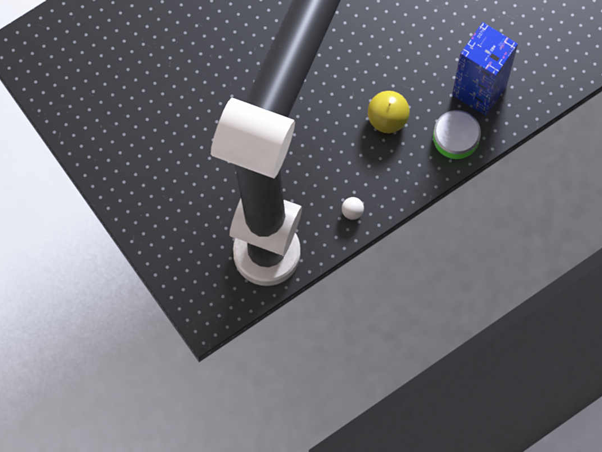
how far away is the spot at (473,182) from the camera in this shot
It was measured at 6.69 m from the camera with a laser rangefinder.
6.69 m

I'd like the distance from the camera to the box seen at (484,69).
5.15 m

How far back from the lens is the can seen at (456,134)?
5.34 m

